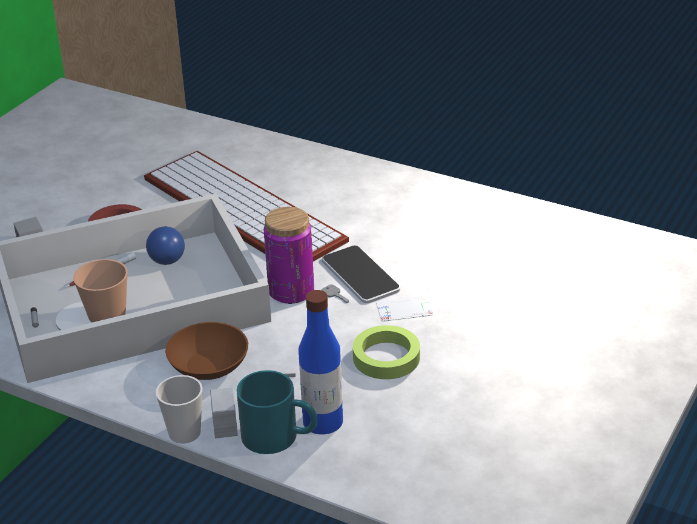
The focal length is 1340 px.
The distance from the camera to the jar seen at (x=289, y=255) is 217 centimeters.
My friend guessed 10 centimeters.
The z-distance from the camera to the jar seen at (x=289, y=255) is 217 centimeters.
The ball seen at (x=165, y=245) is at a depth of 229 centimeters.
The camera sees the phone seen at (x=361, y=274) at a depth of 228 centimeters.
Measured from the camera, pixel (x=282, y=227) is 215 centimeters away.
